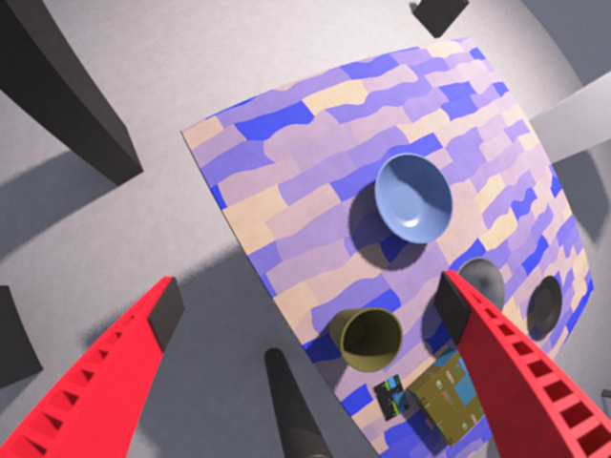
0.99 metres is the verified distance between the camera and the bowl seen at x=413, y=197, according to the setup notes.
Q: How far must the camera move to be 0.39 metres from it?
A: 0.6 metres.
